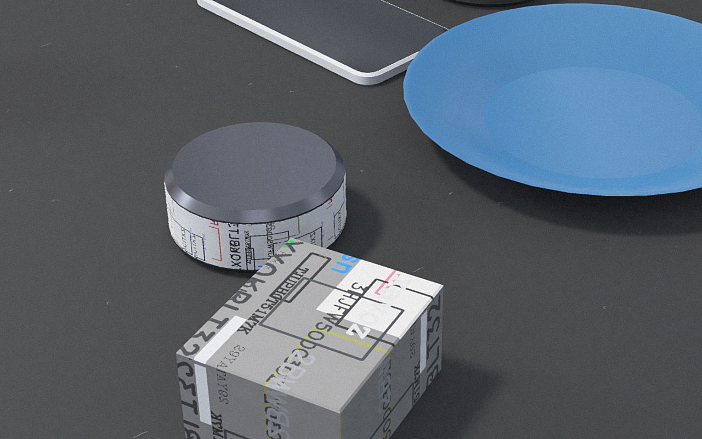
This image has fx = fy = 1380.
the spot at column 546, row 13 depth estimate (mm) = 802
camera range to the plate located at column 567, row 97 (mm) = 754
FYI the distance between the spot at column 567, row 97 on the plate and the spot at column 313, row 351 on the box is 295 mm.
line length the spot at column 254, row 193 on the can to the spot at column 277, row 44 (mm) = 213
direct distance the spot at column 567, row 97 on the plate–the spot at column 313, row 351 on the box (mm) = 295
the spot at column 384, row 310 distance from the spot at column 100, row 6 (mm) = 408
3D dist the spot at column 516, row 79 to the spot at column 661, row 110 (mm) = 83
